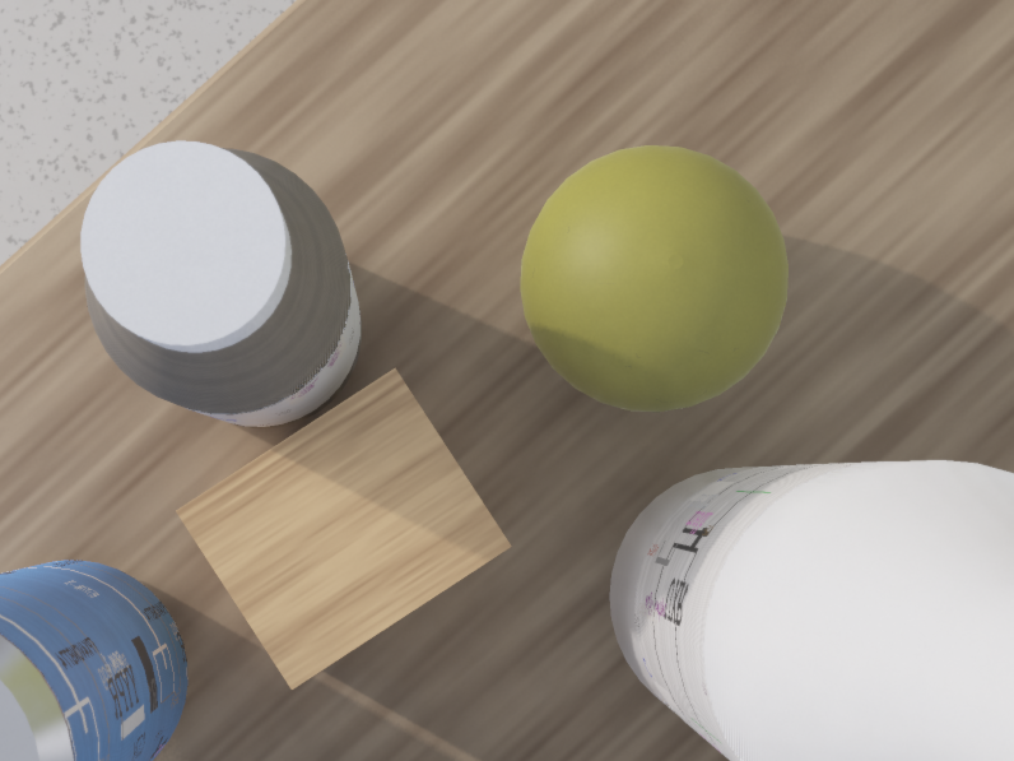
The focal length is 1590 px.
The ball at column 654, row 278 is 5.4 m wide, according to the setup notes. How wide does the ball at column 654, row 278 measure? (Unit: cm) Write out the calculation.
5.4 m can't be right, so I'll go by the picture.
Distance ~ 32.9 cm
Endpoints: (521, 278), (787, 278)
Size in pixels = 787 - 521 = 266 px
Real size = distance * size in pixels / focal length = 32.9 * 266 / 1590 = 5.5 cm
